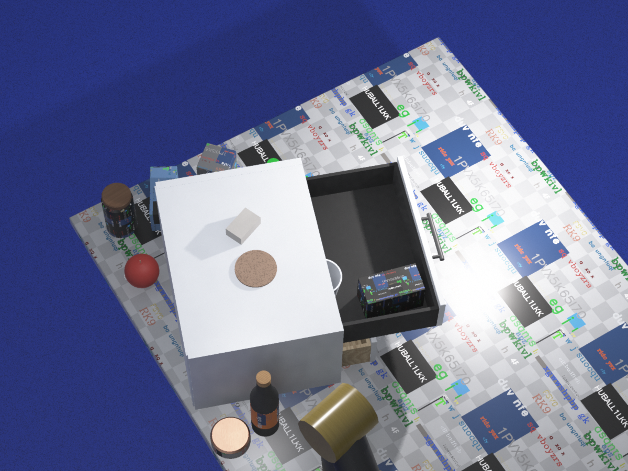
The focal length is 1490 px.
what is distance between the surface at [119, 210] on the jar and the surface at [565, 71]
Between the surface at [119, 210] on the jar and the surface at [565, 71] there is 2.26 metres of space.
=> 2.26 metres
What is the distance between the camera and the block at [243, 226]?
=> 3.6 metres
